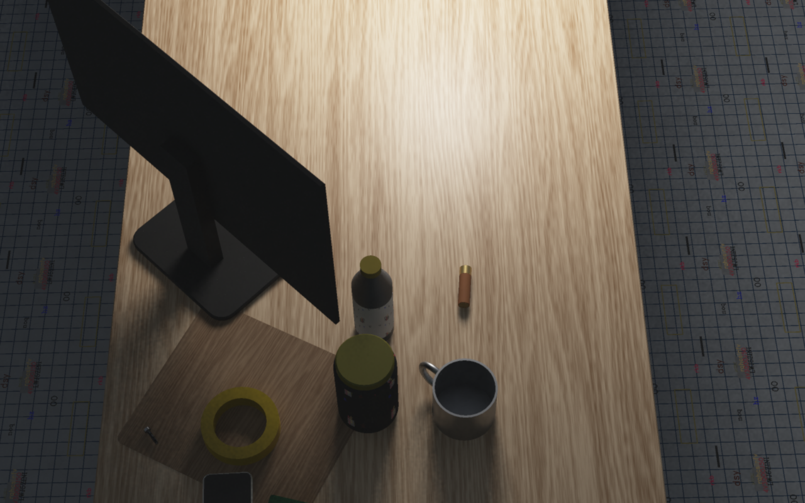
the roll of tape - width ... 0.11 m
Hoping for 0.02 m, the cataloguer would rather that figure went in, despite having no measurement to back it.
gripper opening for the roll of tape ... 0.11 m
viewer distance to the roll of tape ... 2.05 m
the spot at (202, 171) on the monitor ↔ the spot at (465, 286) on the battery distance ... 0.44 m
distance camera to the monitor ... 1.98 m
